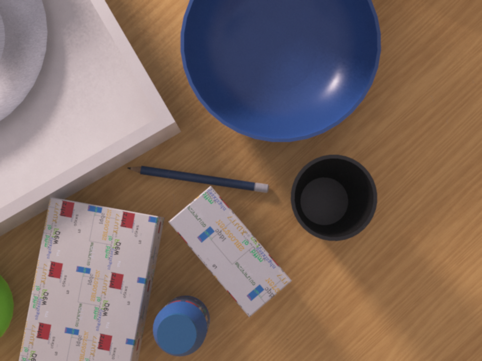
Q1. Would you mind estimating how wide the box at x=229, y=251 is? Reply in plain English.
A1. 3.8 centimetres wide.

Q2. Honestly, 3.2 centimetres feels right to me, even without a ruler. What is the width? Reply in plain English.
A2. That'd be about 3.8 centimetres.

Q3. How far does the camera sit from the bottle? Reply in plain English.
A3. About 69.3 centimetres.

